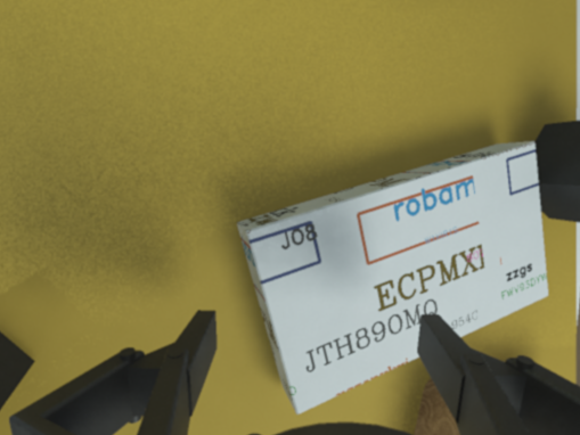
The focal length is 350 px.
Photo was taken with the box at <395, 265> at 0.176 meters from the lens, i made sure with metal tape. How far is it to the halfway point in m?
0.088
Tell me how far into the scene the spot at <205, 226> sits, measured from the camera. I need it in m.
0.169
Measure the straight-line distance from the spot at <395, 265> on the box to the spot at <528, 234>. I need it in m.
0.088
